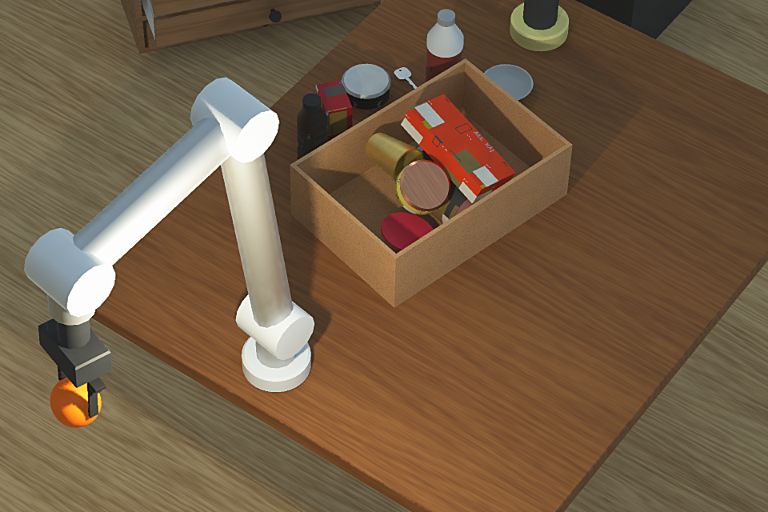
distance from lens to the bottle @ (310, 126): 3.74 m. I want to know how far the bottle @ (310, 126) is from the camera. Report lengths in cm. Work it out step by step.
Distance from the camera = 374.0 cm, as given
There's nothing to calculate: the depth is 374.0 cm.
